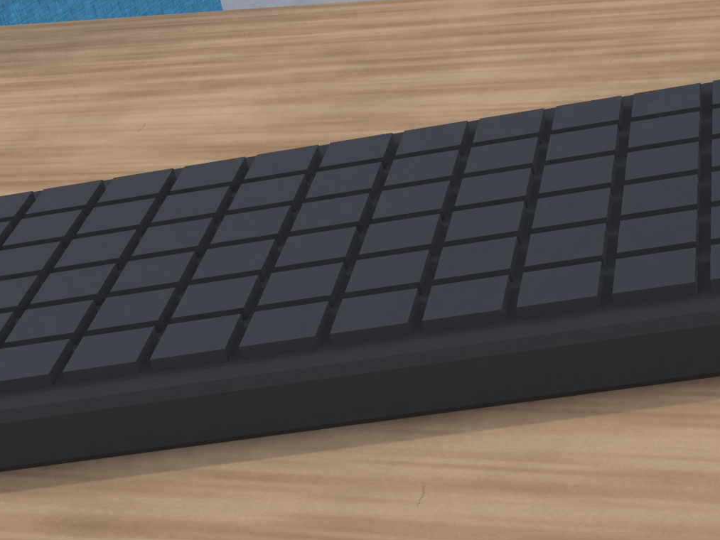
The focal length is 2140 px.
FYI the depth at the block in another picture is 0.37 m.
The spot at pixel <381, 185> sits 0.503 m from the camera.
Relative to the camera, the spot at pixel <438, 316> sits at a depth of 0.422 m.
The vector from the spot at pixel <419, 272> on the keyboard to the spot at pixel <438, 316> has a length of 0.024 m.
